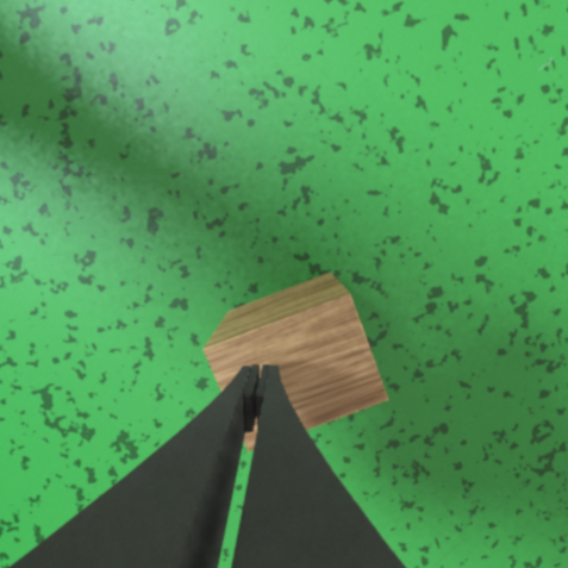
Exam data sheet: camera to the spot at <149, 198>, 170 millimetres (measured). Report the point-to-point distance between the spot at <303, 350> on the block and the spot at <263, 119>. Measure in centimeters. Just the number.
10.6

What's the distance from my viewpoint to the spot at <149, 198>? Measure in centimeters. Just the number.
17

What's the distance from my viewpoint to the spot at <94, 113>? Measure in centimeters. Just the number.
16.4

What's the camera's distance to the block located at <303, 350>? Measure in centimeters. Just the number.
12.3

